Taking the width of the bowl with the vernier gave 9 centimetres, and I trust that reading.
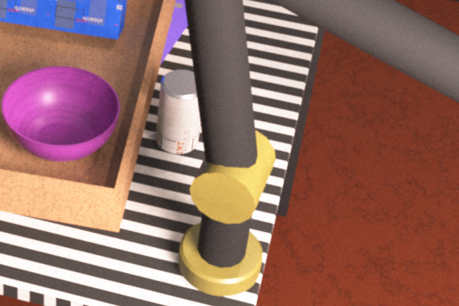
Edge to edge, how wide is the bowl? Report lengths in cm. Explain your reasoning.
Physical span = 9.0 cm, as given
Answer: 9.0 cm
